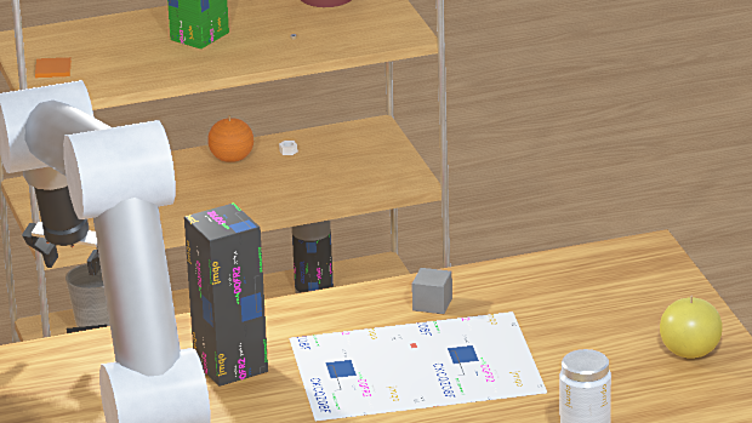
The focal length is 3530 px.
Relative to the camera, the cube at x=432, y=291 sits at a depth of 4.62 m.
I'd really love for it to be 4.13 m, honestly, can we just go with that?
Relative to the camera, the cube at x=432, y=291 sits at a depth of 4.62 m.
